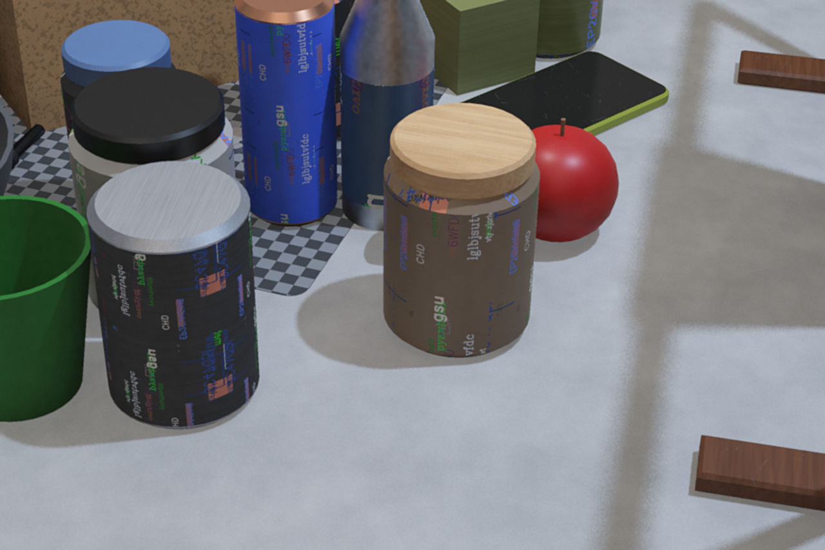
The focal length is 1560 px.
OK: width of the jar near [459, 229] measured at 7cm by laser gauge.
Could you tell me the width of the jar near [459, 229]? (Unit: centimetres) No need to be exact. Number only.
7

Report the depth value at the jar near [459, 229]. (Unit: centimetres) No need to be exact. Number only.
69

